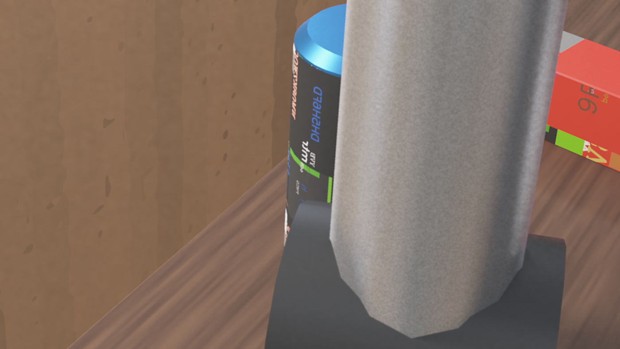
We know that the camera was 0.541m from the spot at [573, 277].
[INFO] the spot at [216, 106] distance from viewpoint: 1.184m
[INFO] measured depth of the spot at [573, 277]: 0.541m
